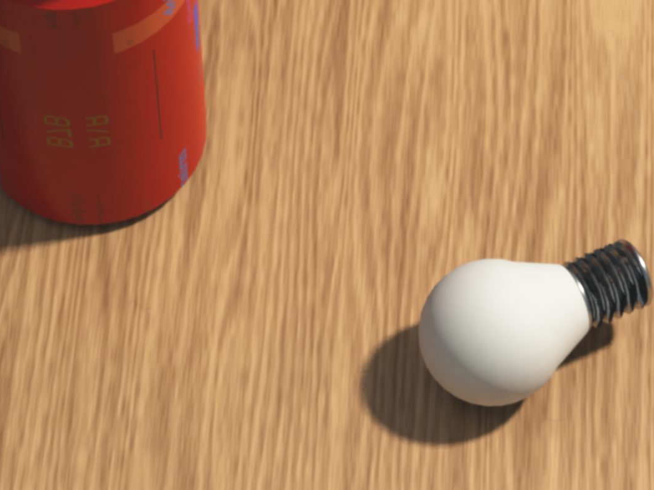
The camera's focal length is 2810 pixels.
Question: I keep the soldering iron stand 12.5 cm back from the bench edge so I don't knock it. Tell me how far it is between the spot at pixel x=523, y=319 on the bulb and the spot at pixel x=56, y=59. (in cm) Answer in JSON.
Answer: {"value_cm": 17.8}

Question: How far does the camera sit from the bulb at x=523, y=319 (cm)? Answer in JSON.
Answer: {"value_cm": 94.4}

